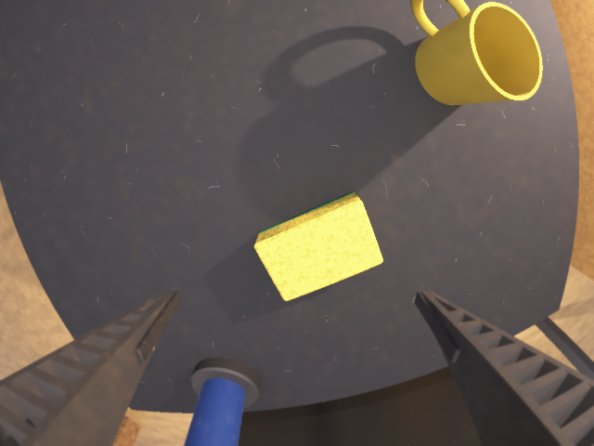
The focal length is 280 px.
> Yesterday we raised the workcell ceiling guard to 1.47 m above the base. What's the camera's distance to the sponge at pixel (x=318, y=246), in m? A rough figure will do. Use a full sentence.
Along the camera's viewing axis, the sponge at pixel (x=318, y=246) is 0.22 m out.
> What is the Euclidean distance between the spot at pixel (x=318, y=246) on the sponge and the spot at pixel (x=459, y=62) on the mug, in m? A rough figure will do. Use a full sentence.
The distance from the spot at pixel (x=318, y=246) on the sponge to the spot at pixel (x=459, y=62) on the mug is 0.17 m.
